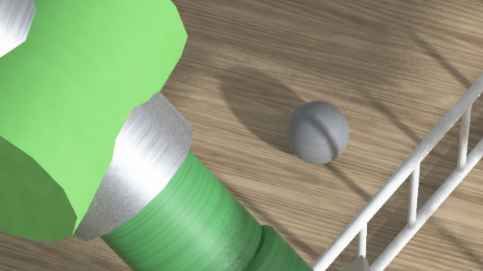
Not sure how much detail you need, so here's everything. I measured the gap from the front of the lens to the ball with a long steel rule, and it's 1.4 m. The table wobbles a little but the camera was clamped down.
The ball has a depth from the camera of 1.4 m.
